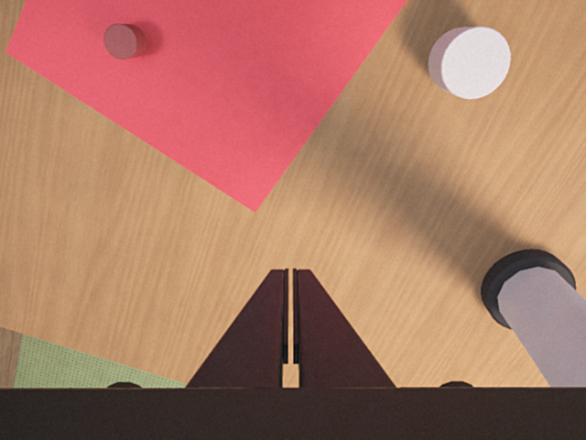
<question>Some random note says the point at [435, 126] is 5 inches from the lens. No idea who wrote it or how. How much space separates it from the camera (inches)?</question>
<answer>The camera is 16.3 inches from the point at [435, 126].</answer>
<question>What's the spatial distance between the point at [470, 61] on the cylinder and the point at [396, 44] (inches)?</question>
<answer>Approximately 2.7 inches.</answer>
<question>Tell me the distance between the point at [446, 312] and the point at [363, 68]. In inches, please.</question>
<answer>Roughly 10.9 inches.</answer>
